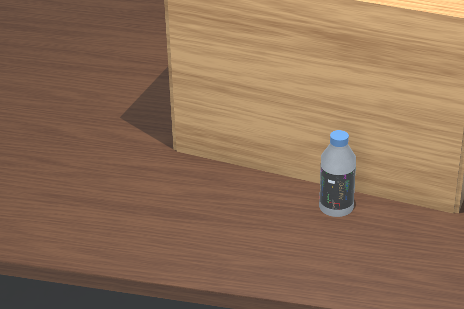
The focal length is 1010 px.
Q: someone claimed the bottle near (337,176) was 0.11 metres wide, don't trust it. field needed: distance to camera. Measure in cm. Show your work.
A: True size: about 5.7 cm
Edges: (320, 172), (355, 174)
Apparent size = sqrt((355 - 320)^2 + (174 - 172)^2) = 35 px
Depth = focal length * true size / apparent size = 1010 * 5.7 / 35 = 164.5 cm
